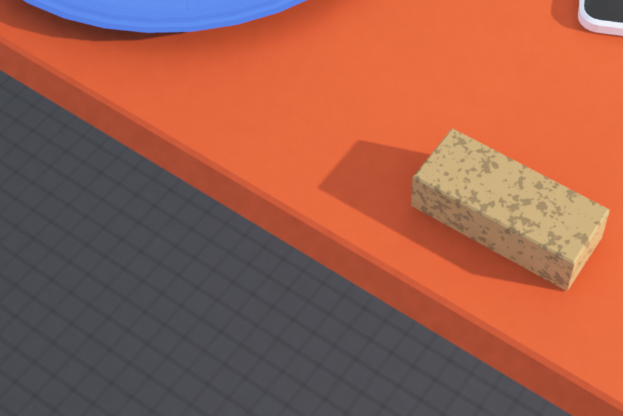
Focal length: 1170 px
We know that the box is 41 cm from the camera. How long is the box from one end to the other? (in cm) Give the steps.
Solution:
Depth ≈ 41.0 cm (as stated)
Endpoints: (425, 161), (592, 252)
Apparent size = √((592 − 425)² + (252 − 161)²) = 190 px
Real size = depth × apparent size / focal length = 41.0 × 190 / 1170 = 6.7 cm
